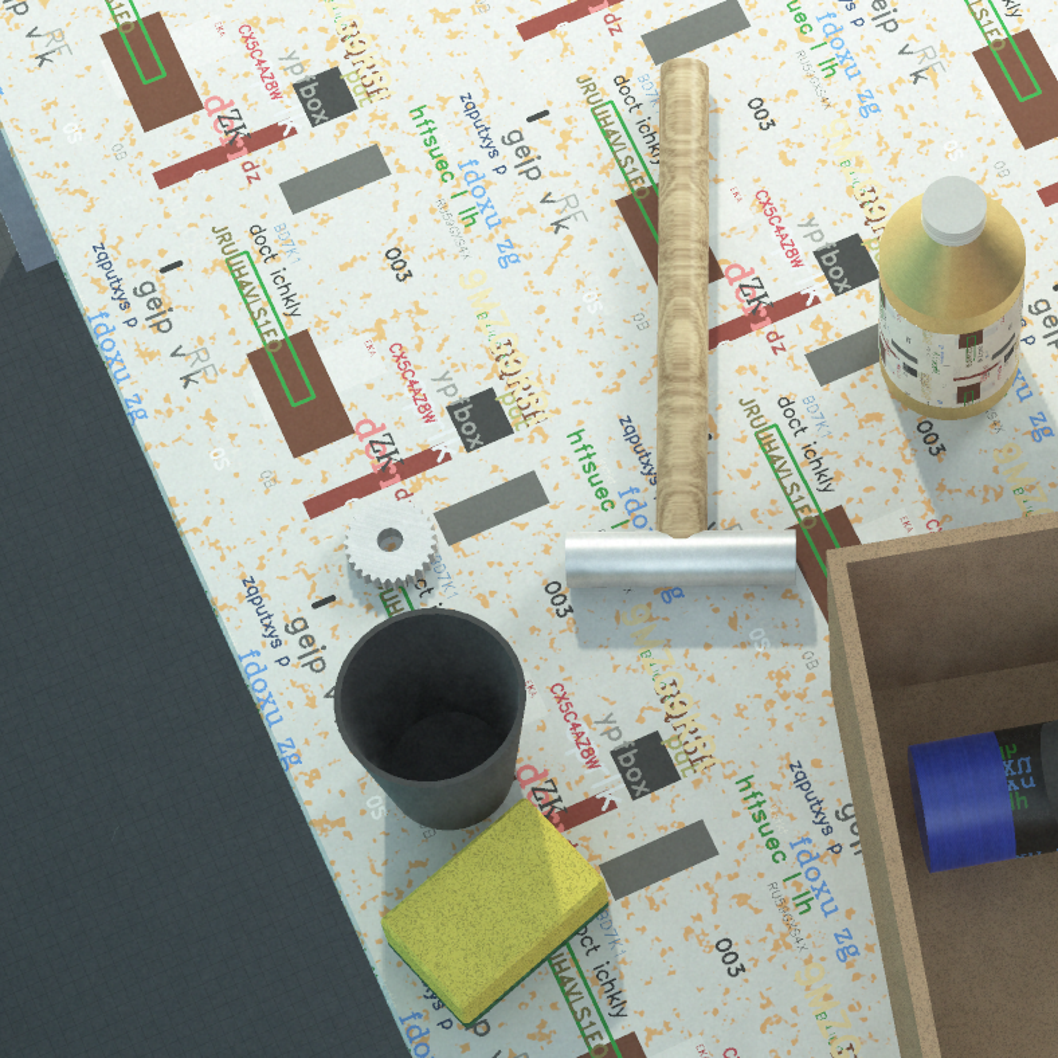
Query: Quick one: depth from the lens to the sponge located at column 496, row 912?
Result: I'd say 1.95 m.
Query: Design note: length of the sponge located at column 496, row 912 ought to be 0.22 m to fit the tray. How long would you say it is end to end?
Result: Looks like 0.09 m.
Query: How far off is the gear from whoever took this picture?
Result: That's 2.04 m.
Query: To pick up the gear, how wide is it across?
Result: It's about 0.04 m across.
